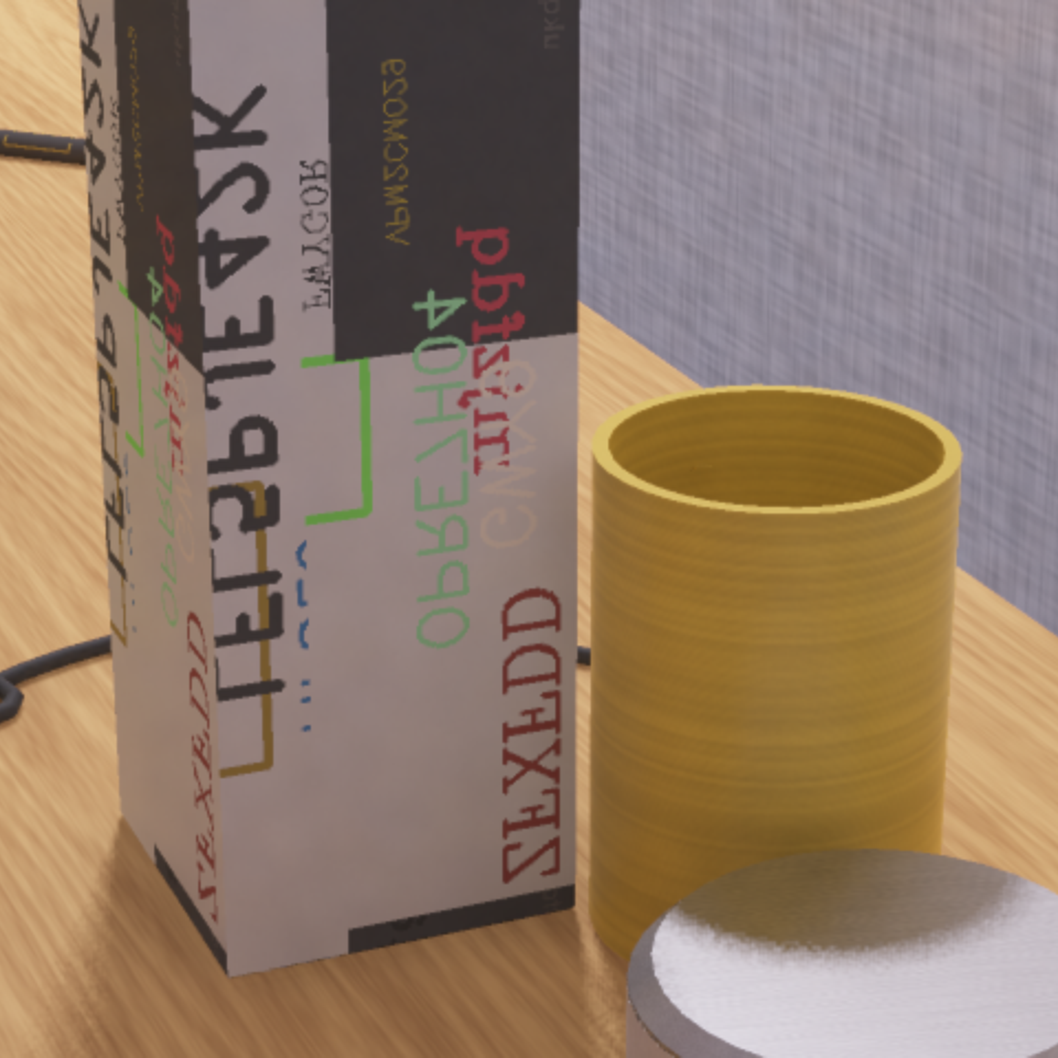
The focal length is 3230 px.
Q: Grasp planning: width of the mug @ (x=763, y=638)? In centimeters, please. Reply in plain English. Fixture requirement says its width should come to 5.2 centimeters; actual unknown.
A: Edge to edge, the mug @ (x=763, y=638) spans 6.5 centimeters.
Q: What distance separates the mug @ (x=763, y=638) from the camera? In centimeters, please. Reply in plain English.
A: The depth at the mug @ (x=763, y=638) is 56.8 centimeters.
